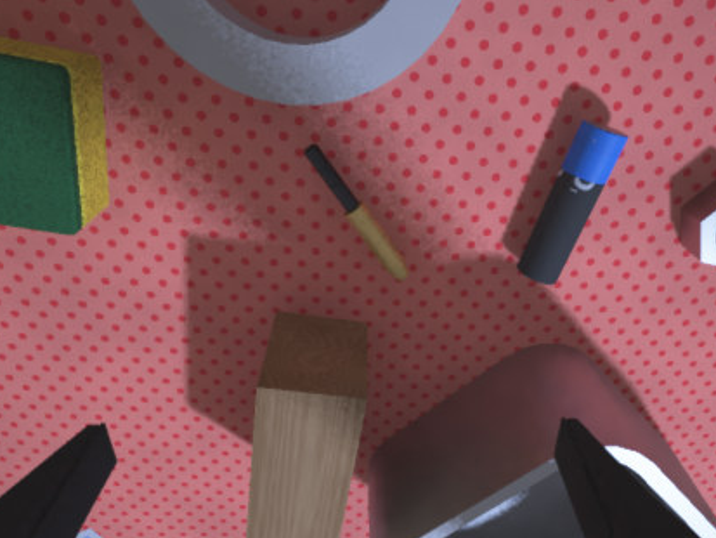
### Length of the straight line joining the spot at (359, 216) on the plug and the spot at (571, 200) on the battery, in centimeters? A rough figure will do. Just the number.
8

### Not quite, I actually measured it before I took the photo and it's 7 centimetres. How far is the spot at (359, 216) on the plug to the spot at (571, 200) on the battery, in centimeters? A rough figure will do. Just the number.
7

